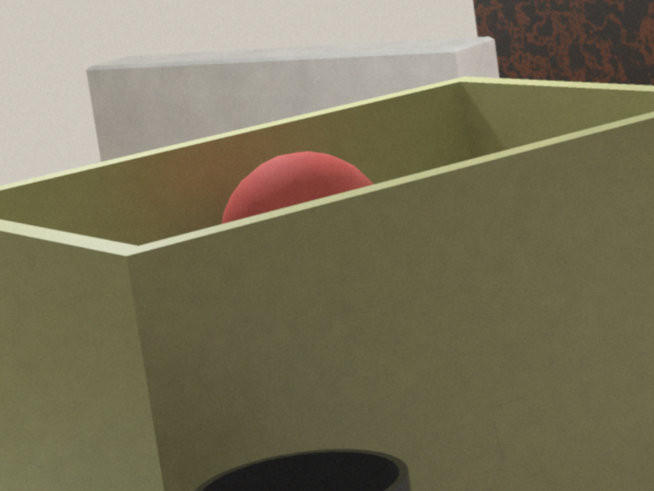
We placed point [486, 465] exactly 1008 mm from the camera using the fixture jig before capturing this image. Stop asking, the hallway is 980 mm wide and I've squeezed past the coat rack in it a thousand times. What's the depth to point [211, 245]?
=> 917 mm.
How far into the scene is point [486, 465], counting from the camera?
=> 1008 mm.
